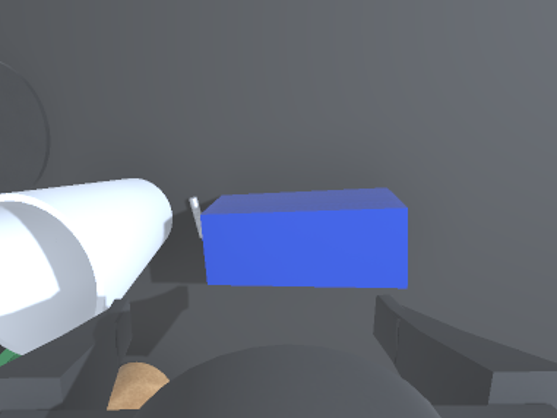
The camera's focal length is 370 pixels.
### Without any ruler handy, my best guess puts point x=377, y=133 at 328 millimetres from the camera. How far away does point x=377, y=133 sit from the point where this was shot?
209 millimetres

